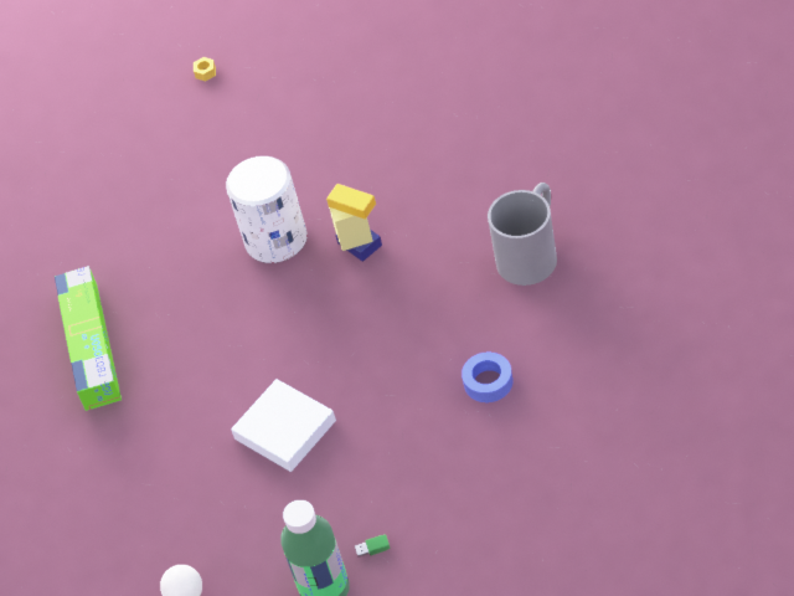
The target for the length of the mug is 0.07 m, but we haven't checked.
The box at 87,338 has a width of 0.04 m.
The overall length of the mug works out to 0.11 m.
